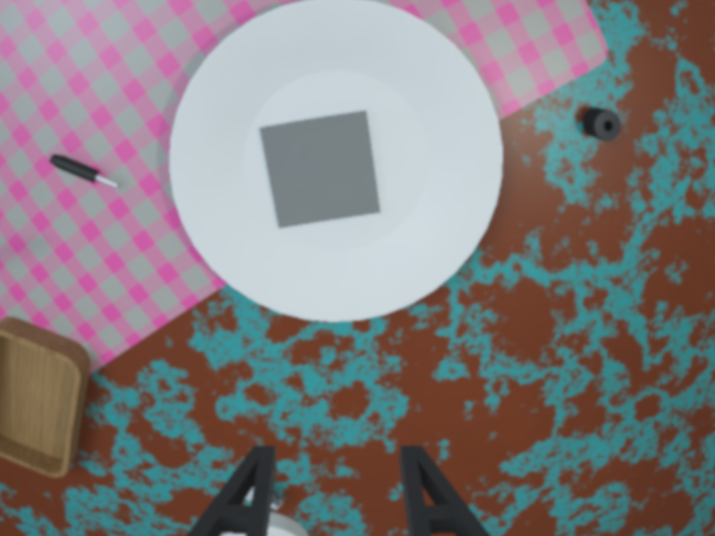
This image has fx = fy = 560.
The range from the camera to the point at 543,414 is 45.1 cm.
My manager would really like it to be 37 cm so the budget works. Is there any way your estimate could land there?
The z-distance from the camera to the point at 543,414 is 45.1 cm.
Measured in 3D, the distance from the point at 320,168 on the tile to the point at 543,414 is 27.9 cm.
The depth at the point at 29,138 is 34.2 cm.
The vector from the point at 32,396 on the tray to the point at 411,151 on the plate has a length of 36.6 cm.
